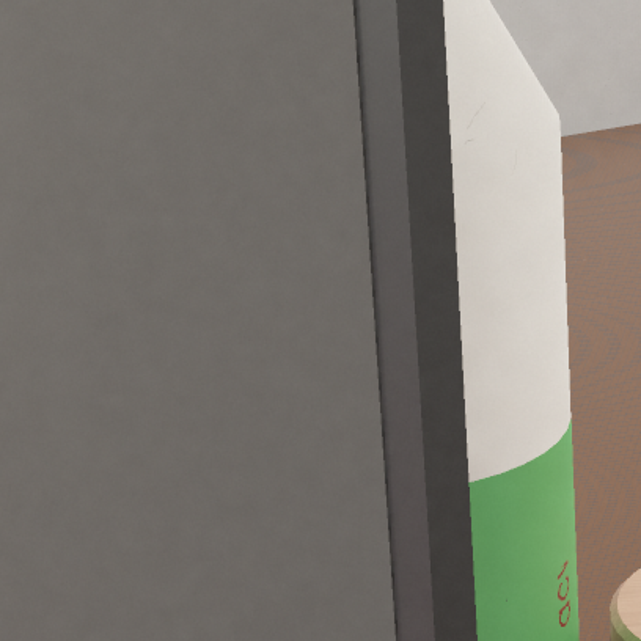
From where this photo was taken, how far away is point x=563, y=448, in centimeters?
Roughly 63 cm

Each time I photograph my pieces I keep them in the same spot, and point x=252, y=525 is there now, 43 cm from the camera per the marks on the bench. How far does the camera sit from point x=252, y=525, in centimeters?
43 cm

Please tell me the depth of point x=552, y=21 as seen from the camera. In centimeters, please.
Roughly 456 cm

